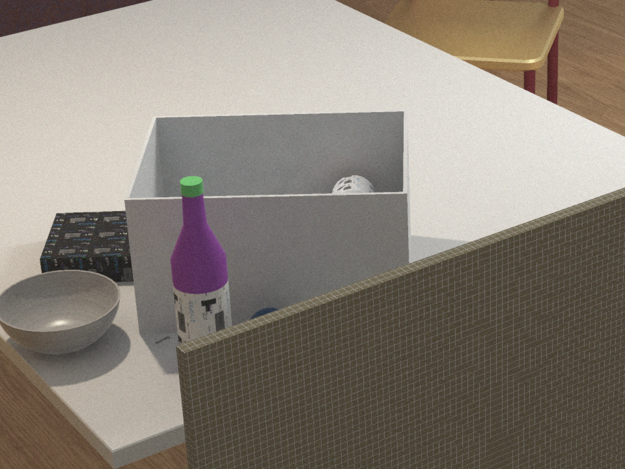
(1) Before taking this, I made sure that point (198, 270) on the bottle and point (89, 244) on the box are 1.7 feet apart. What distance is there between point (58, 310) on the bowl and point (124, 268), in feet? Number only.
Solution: 0.5
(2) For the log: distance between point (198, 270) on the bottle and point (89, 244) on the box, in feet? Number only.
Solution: 1.7
